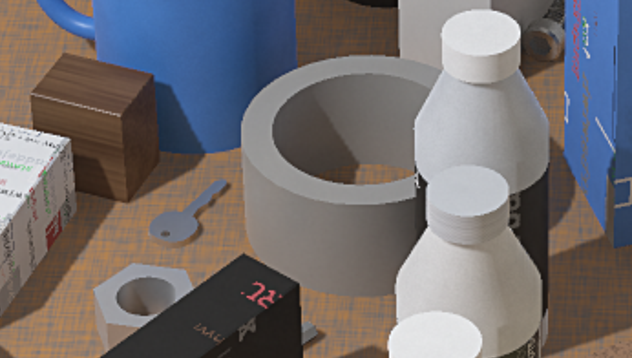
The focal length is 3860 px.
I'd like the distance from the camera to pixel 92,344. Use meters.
1.56
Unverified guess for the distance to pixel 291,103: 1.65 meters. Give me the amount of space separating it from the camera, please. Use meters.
1.61
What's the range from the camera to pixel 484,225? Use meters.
1.39
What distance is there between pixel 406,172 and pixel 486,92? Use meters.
0.18
